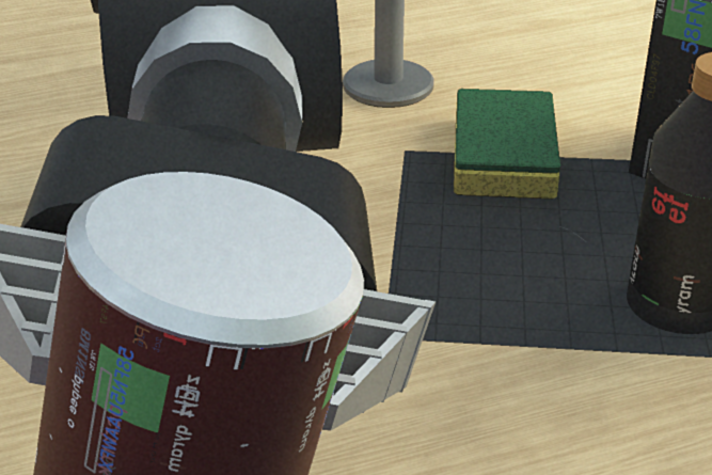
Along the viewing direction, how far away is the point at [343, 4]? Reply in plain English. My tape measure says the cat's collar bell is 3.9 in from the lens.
Roughly 39.5 in.
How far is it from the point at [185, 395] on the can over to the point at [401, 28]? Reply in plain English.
roughly 24.2 in
